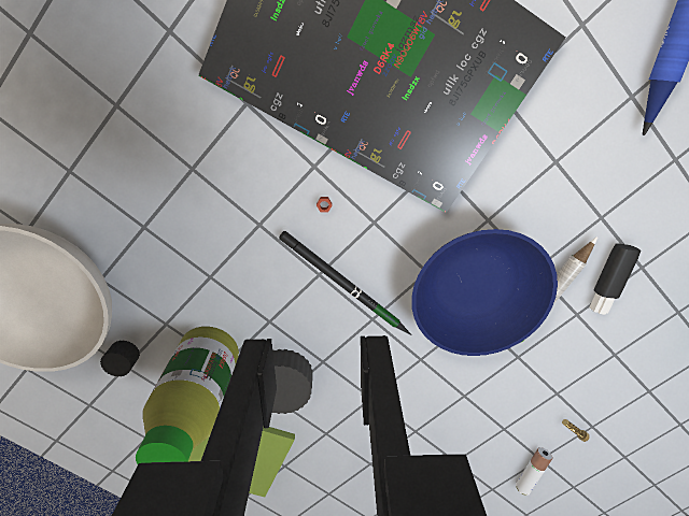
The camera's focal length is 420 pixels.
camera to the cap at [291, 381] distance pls 33.8 centimetres
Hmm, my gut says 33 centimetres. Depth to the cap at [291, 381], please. 33.8 centimetres
